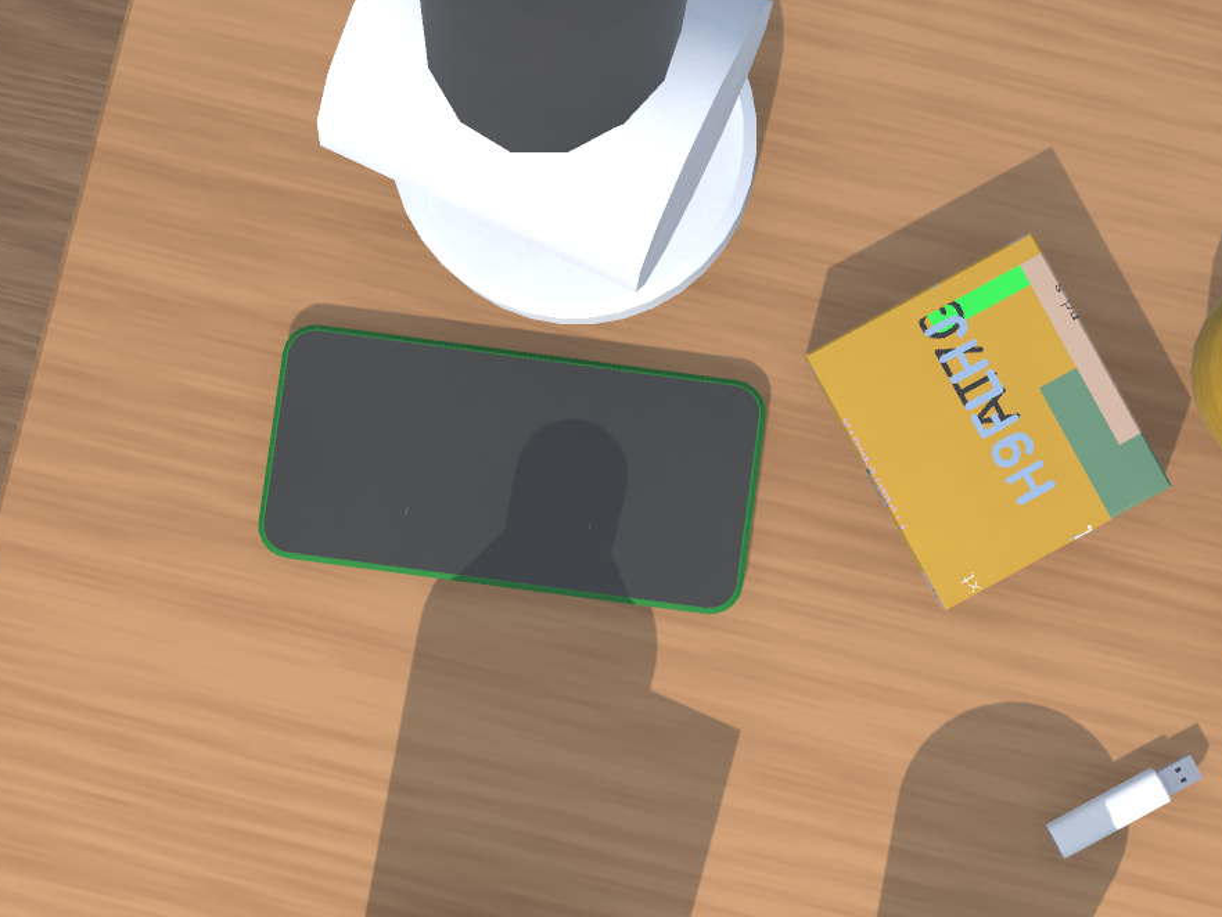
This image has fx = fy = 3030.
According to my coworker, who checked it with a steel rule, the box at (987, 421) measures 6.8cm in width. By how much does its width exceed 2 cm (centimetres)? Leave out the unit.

4.8

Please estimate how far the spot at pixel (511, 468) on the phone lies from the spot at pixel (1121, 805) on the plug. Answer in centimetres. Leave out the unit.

18.5

